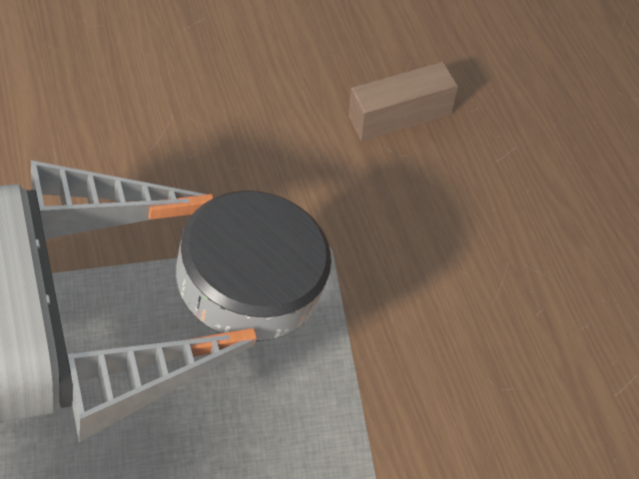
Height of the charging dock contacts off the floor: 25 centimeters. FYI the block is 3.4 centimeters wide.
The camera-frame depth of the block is 56.1 centimeters.
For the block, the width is 3.4 centimeters.
